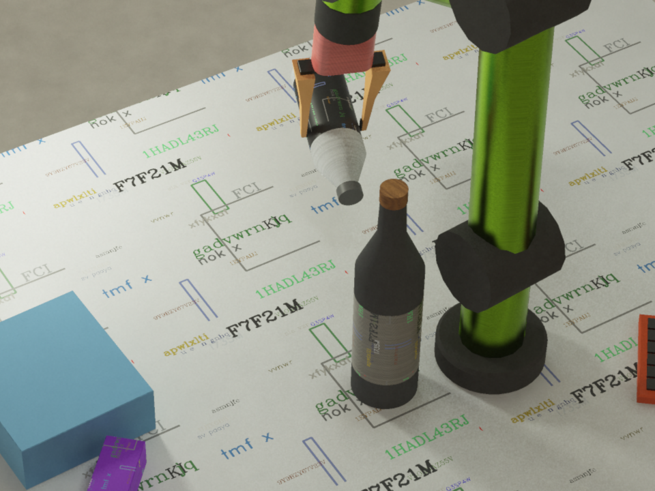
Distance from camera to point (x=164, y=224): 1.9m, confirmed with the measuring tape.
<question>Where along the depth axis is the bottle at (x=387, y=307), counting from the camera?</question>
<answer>about 1.67m</answer>
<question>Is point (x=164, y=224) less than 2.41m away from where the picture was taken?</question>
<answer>yes</answer>
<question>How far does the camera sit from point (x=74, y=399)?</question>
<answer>about 1.69m</answer>
